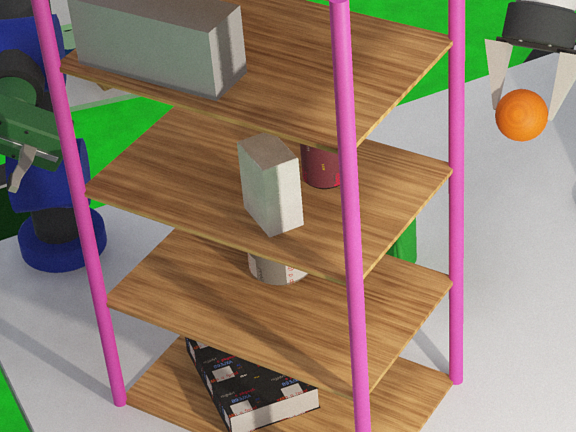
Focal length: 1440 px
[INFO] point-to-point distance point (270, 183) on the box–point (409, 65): 0.19 m
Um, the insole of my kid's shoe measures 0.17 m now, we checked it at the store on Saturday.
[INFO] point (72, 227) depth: 2.07 m
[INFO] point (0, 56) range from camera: 1.78 m
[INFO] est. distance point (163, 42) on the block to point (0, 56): 0.39 m
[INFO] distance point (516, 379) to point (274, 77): 0.58 m
